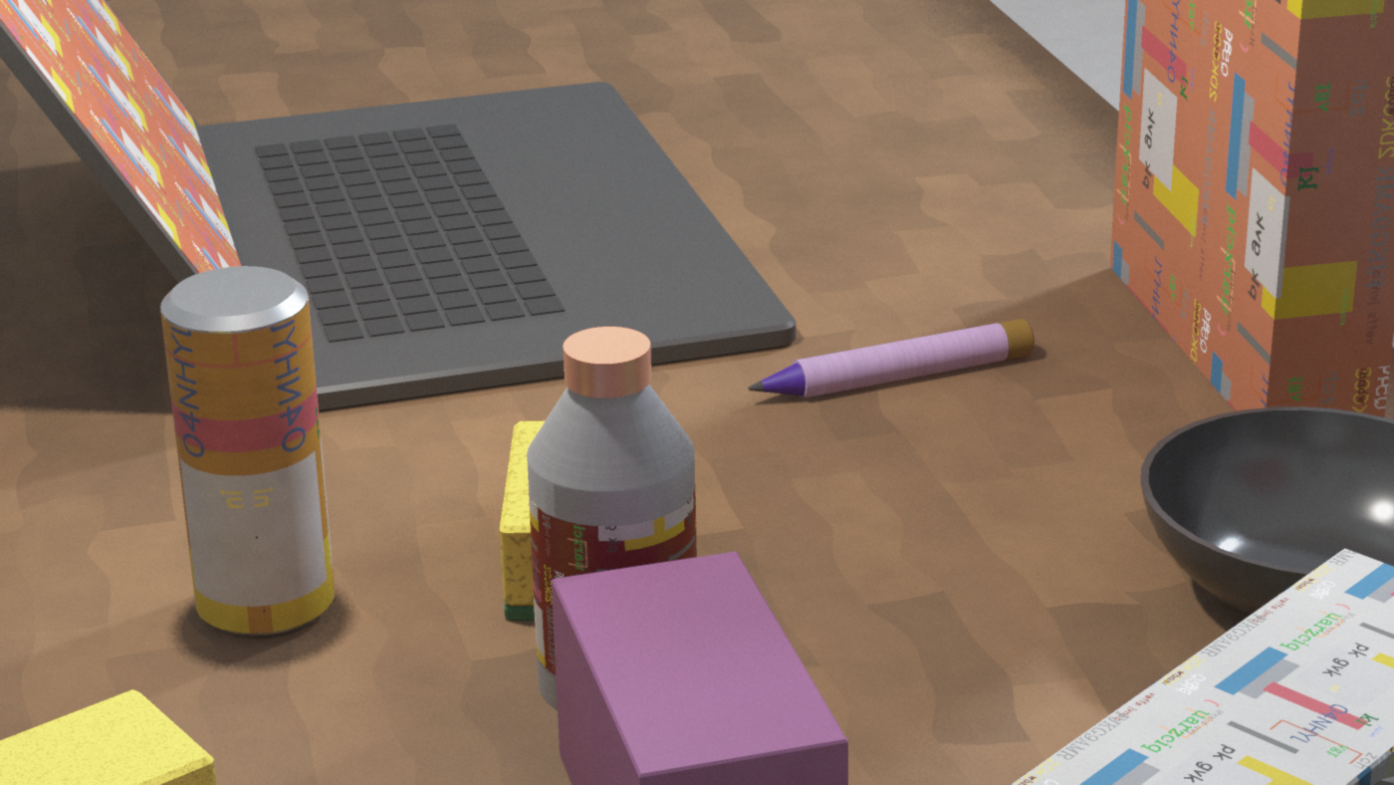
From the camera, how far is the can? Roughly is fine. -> Approximately 95 centimetres.
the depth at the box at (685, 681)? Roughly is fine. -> Estimated at 82 centimetres.
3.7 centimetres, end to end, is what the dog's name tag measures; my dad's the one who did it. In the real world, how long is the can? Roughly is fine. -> Somewhere around 14 centimetres.
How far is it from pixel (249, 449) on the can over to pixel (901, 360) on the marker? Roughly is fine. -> Around 34 centimetres.
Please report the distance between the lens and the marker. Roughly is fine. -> Maybe 117 centimetres.
